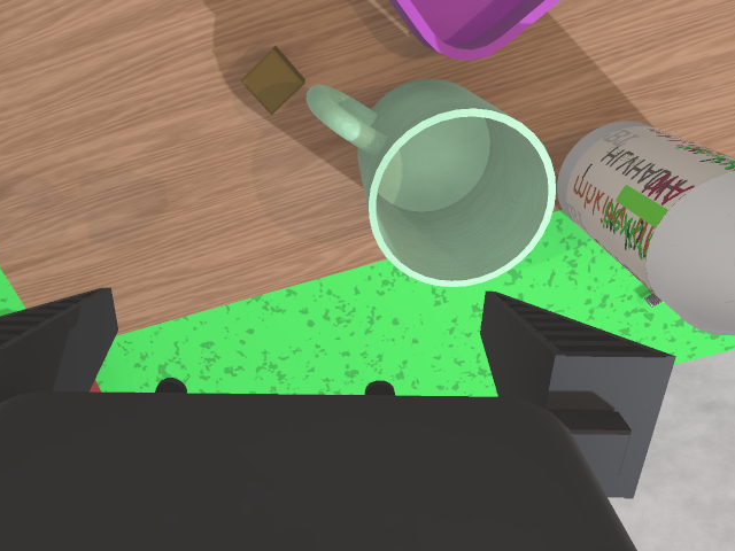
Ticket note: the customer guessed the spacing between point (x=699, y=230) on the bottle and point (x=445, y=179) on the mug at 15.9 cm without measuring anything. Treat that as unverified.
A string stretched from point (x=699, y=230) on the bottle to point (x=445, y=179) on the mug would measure 13.8 cm.
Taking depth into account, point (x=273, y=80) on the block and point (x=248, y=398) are 22.7 cm apart.
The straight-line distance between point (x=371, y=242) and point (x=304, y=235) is 4.1 cm.
